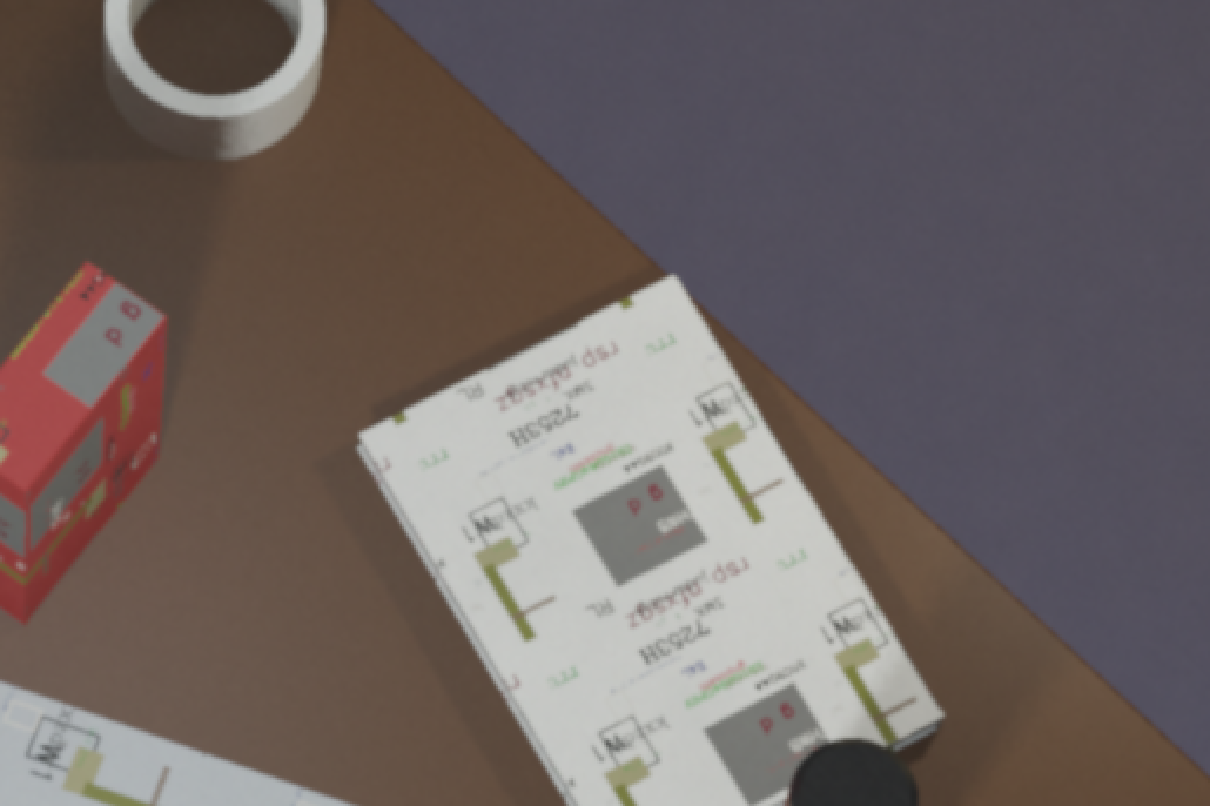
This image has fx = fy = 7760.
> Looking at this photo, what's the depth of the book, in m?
3.32 m.
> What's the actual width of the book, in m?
0.16 m.
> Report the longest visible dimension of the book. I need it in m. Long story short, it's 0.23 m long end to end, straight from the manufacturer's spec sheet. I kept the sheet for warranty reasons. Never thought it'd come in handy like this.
0.23 m.
